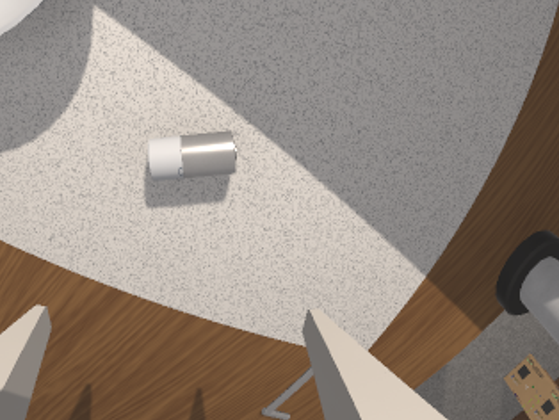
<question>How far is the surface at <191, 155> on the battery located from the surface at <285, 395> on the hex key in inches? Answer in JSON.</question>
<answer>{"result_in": 10.4}</answer>
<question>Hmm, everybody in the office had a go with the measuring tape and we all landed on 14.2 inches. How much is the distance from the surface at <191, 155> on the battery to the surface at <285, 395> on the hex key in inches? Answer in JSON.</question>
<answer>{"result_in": 14.2}</answer>
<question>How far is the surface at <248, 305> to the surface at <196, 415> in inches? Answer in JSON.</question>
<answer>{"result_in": 8.6}</answer>
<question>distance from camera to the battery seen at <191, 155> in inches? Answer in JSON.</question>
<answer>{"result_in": 11.8}</answer>
